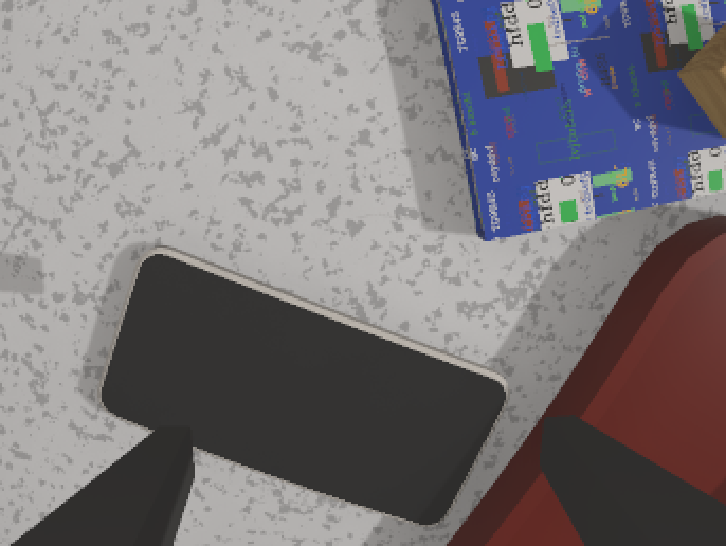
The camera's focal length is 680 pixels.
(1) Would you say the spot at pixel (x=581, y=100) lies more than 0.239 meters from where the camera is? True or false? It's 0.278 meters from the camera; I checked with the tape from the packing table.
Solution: true
